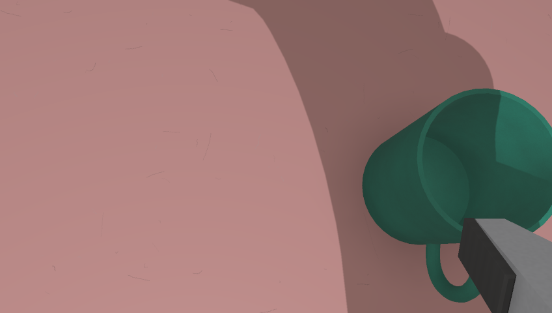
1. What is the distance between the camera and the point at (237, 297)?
approximately 0.368 m
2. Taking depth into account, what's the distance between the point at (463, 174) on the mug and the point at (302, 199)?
approximately 0.129 m
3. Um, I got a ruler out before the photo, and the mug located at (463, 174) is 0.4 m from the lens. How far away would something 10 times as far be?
4 m
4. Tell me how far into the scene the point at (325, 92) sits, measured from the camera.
approximately 0.405 m
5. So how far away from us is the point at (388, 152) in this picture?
approximately 0.341 m
